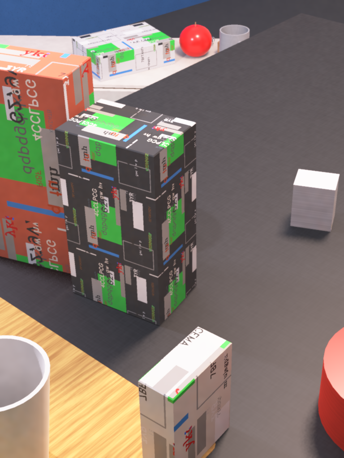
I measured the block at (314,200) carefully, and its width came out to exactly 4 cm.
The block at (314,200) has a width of 4 cm.
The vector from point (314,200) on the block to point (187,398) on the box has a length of 32 cm.
